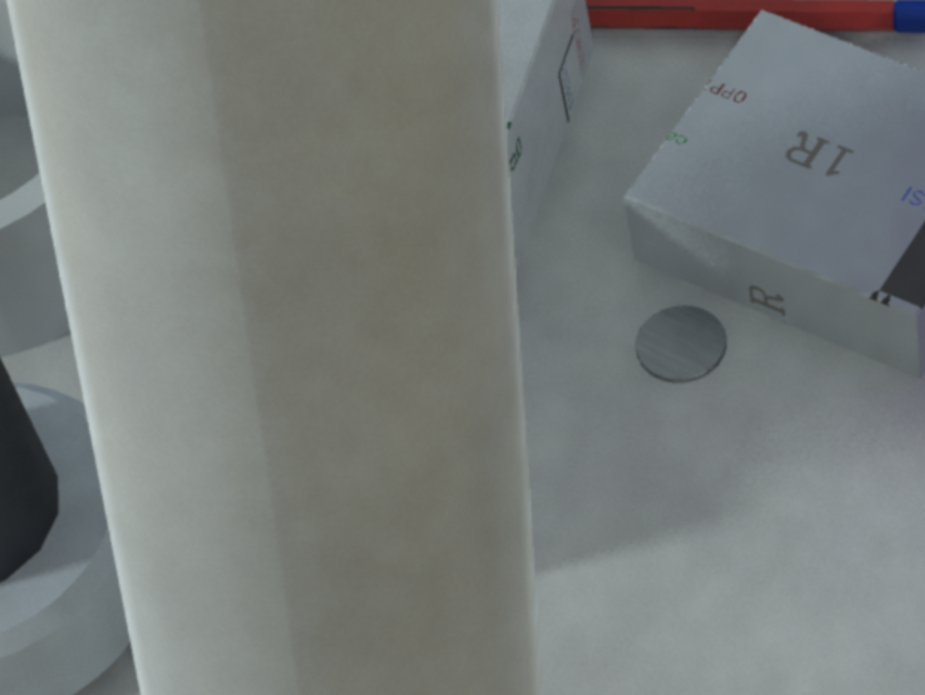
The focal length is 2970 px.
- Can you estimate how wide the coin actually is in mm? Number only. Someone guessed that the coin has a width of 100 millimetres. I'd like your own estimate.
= 23
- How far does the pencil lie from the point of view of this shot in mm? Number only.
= 828
